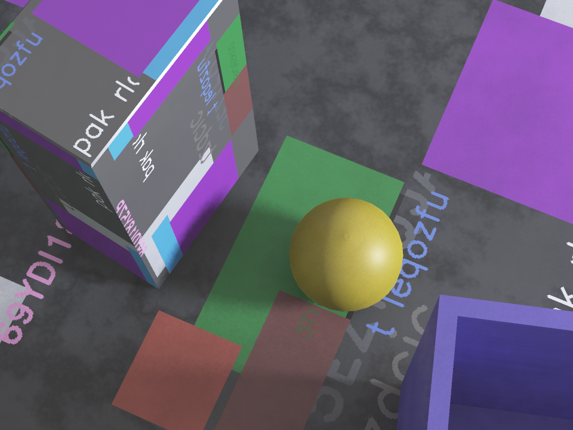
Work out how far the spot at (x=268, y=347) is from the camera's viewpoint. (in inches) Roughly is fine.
Around 20 in

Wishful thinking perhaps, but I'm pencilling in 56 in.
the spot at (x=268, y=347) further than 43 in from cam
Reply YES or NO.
NO

